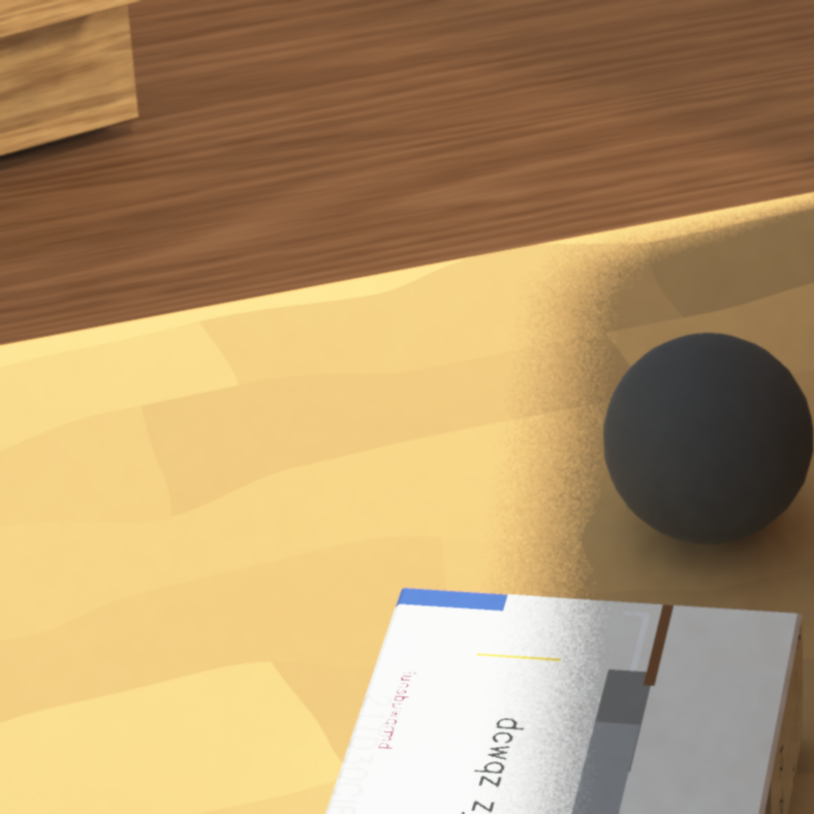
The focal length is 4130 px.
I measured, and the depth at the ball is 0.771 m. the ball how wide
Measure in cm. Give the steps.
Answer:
Depth ~ 77.1 cm (your figure)
Opposite edges: (608, 411), (809, 465)
Size in pixels = sqrt((809 - 608)**2 + (465 - 411)**2) = 208 px
Real size = depth * size in pixels / focal length = 77.1 * 208 / 4130 = 3.9 cm
